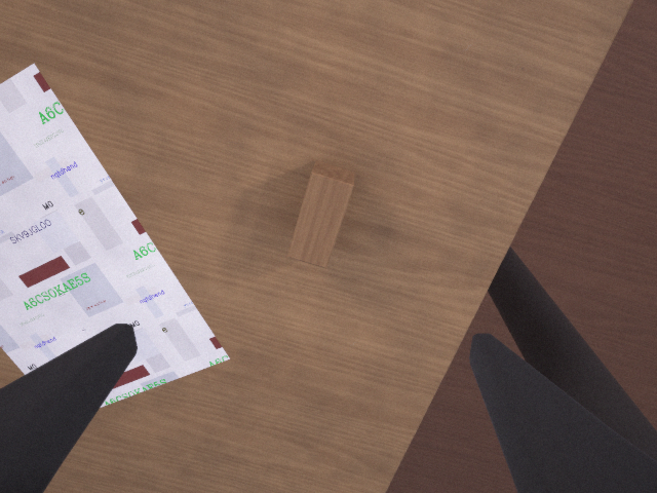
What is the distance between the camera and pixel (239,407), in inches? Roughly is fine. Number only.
18
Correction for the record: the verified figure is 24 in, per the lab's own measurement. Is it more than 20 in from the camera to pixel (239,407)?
Yes
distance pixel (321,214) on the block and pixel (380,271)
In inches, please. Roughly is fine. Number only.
5
